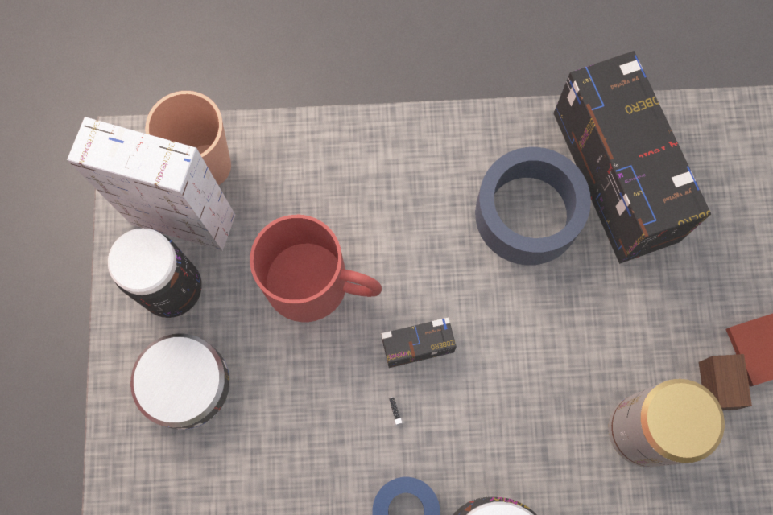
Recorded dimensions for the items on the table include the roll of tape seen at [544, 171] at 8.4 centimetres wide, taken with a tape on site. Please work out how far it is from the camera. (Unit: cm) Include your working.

True span = 8.4 cm (given)
Opposite edges: (482, 181), (580, 230)
Span in the image = sqrt((580 - 482)^2 + (230 - 181)^2) = 110 px
Focal length: about 900 px
Distance from the camera = focal length * true span / span in the image = 900 * 8.4 / 110 = 68.7 cm
